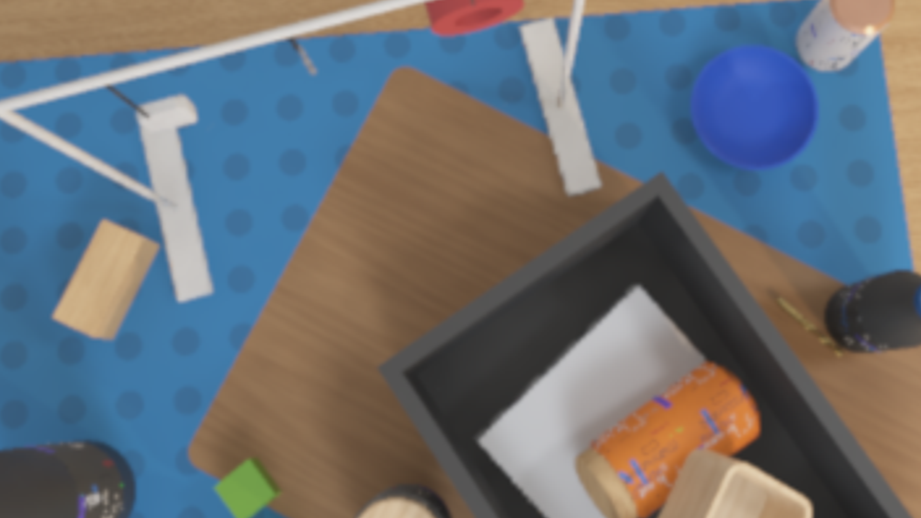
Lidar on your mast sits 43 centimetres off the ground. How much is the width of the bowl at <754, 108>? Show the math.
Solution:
Depth ≈ 118.5 cm
Opposite edges: (692, 107), (817, 107)
Apparent size = 817 − 692 = 125 px
Focal length ≈ 1340 px
True size = depth × apparent size / focal length = 118.5 × 125 / 1340 = 11.1 cm
